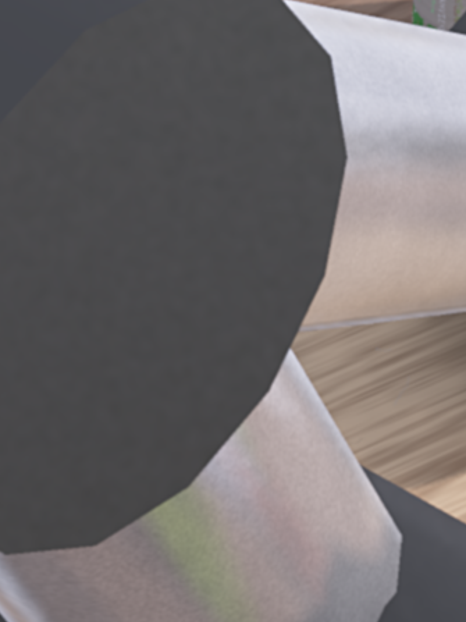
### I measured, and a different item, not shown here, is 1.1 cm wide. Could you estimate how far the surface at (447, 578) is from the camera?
60.8 cm

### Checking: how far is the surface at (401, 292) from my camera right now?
68.3 cm

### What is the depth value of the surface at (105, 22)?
44 cm

